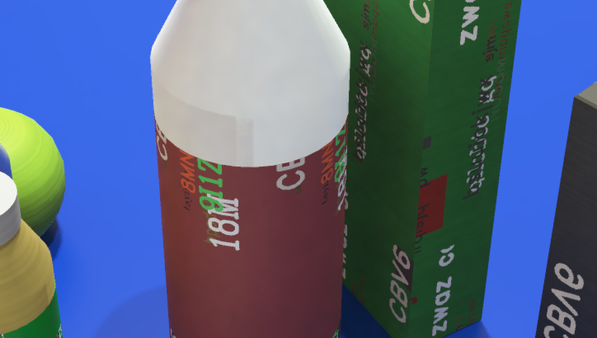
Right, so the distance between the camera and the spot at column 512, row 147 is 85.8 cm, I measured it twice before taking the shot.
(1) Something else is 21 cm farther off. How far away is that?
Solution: Going by the figure you gave, it's 106.8 cm.
